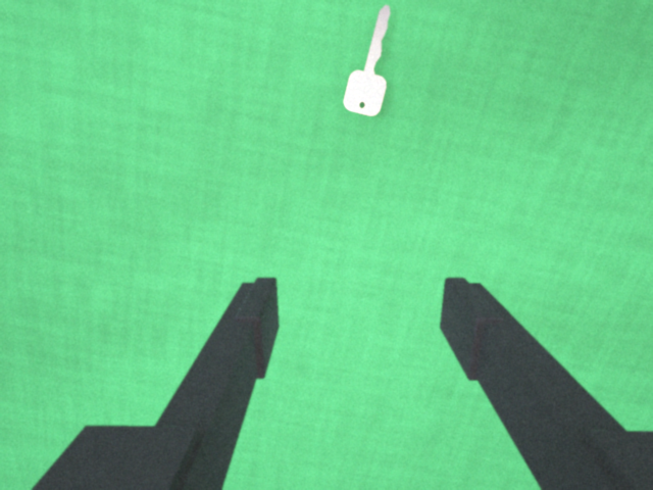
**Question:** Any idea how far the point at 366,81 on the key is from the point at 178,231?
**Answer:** As the crow flies, the point at 366,81 on the key to the point at 178,231 is 144 mm.

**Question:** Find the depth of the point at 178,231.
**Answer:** The point at 178,231 has a depth from the camera of 216 mm.

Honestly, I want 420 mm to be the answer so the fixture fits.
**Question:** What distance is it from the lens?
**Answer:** The camera sees the point at 178,231 at a depth of 216 mm.

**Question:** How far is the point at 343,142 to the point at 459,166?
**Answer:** Between the point at 343,142 and the point at 459,166, the distance is 70 mm.

